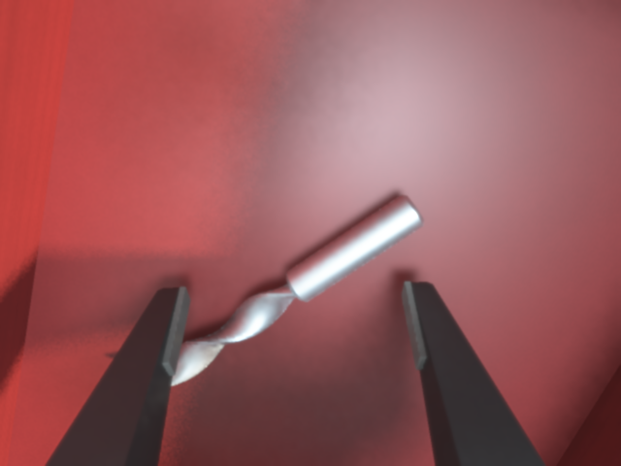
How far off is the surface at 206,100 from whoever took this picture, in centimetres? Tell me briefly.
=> It's roughly 11.1 cm from the lens.
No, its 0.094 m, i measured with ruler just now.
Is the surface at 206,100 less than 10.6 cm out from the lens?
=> yes
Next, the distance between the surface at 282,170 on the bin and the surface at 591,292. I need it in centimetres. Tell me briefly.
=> It comes to 8.4 cm.
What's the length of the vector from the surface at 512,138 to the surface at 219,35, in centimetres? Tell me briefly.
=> I get 6.8 cm.
